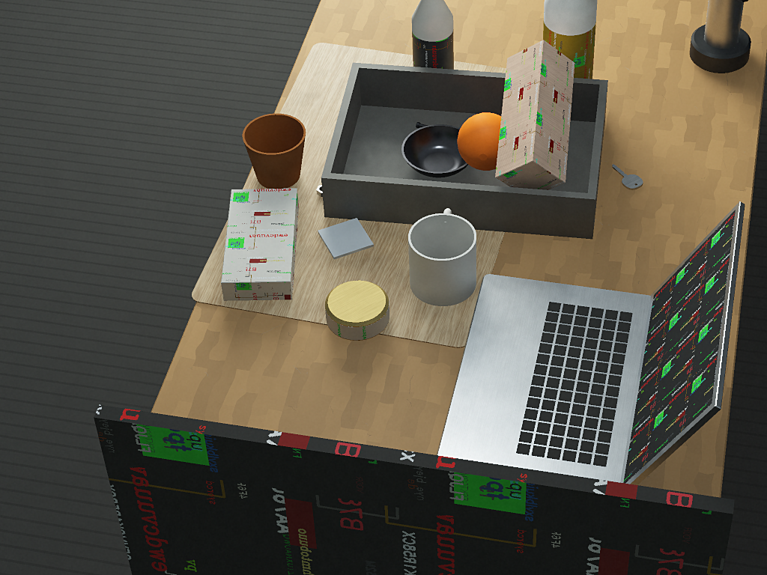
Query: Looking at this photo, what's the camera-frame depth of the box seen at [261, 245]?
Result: Approx. 2.34 meters.
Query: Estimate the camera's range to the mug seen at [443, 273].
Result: Approx. 2.25 meters.
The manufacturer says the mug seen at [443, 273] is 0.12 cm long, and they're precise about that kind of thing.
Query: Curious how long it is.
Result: About 0.12 meters, going by the photo. Is 0.12 cm a typo?
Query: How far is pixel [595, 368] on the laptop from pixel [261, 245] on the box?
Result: Approx. 0.49 meters.
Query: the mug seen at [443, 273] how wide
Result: Approx. 0.09 meters.
